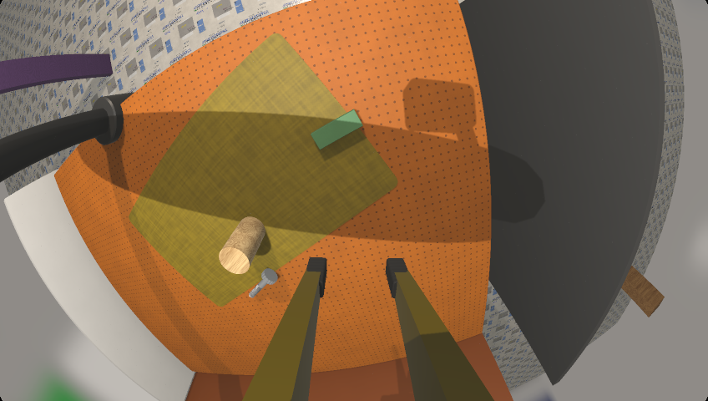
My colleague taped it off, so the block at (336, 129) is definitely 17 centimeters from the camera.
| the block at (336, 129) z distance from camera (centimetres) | 17 |
